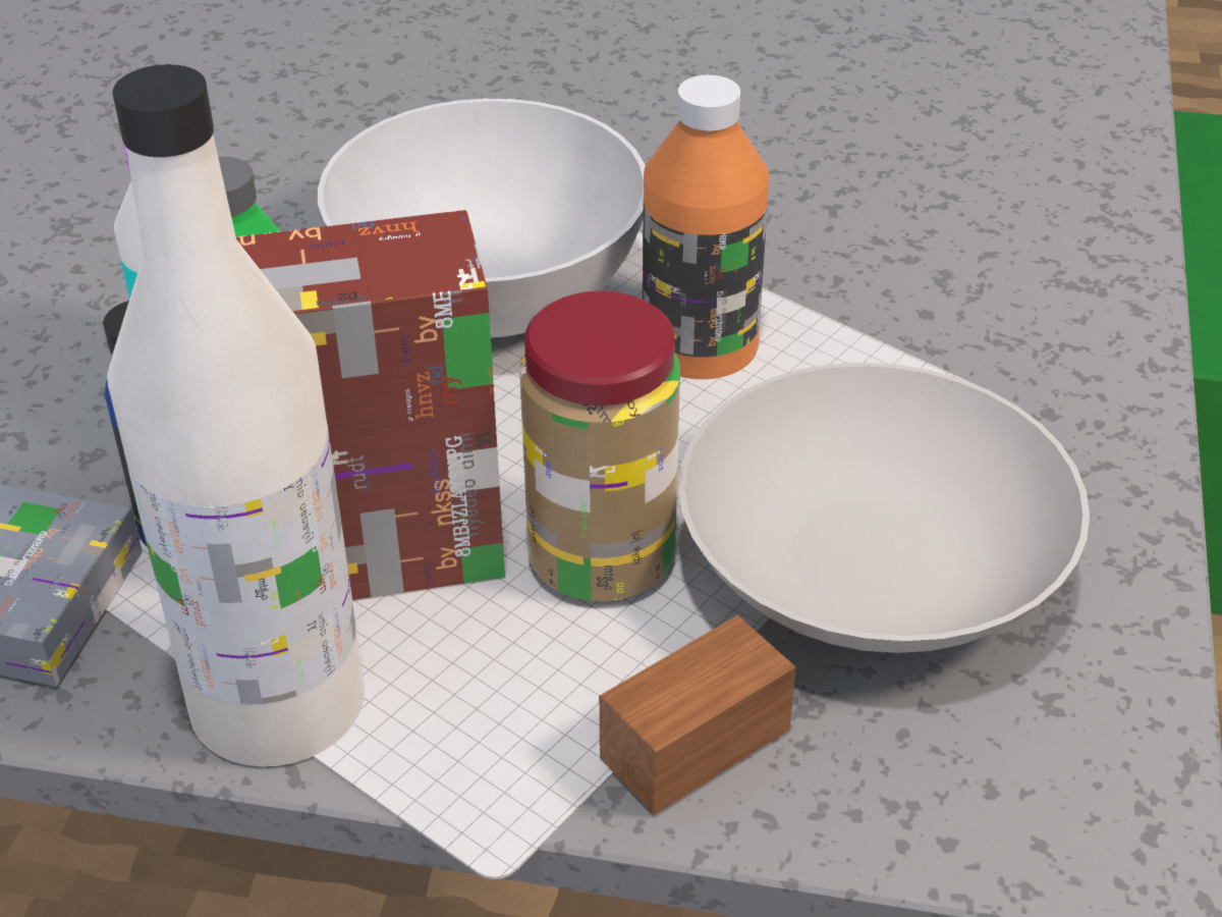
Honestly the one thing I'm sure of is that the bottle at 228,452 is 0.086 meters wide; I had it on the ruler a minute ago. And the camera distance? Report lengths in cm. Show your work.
Physical span: about 8.6 cm (given)
Edges: (121, 438), (320, 390)
Apparent span = sqrt((320 - 121)^2 + (438 - 390)^2) = 205 px
Focal length: about 1800 px
Distance = focal length * physical span / apparent span = 1800 * 8.6 / 205 = 75.5 cm
